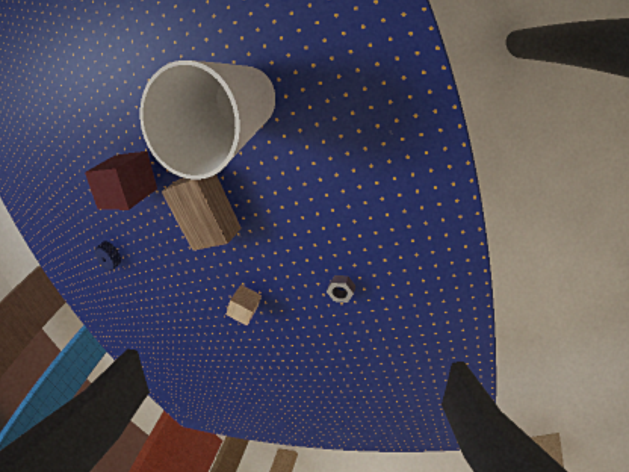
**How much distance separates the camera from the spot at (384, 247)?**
31.8 cm

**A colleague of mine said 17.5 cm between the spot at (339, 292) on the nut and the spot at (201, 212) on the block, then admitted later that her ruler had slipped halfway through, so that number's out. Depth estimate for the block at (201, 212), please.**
31.7 cm

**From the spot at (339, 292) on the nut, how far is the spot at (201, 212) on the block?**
16.8 cm

